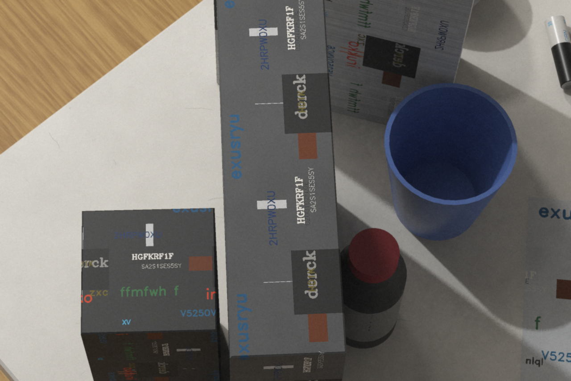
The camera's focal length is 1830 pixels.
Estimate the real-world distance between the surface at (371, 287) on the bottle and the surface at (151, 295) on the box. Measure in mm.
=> About 166 mm
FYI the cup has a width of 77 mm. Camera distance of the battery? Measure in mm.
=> About 1186 mm
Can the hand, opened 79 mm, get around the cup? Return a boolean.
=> True
